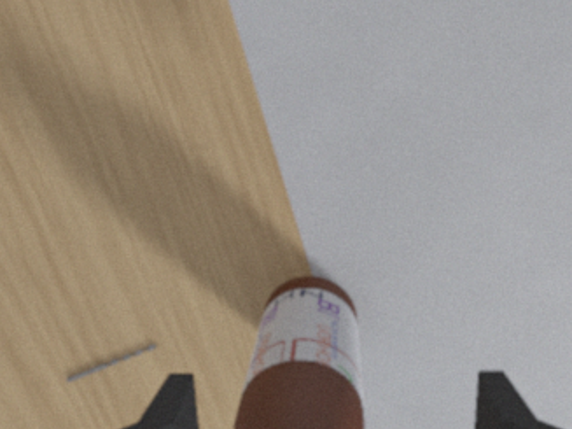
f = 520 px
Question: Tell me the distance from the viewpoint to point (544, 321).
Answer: 27.7 cm

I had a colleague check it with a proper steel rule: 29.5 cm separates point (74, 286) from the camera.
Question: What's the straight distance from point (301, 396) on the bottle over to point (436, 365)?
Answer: 12.9 cm

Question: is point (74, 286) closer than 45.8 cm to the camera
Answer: yes

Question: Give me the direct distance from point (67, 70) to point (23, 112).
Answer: 3.2 cm

